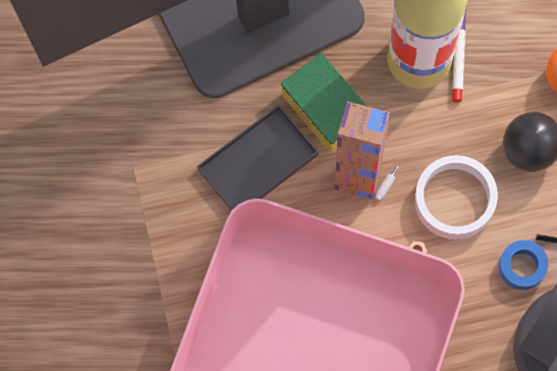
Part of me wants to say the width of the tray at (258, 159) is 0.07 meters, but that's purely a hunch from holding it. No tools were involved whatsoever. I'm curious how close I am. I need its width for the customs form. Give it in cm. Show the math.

Distance from the camera ≈ 160.0 cm
Edges: (238, 134), (277, 185)
Span in pixels = √((277 − 238)² + (185 − 134)²) = 64 px
Focal length ≈ 1380 px
Real span = distance from the camera × span in pixels ÷ focal length = 160.0 × 64 ÷ 1380 = 7.4 cm
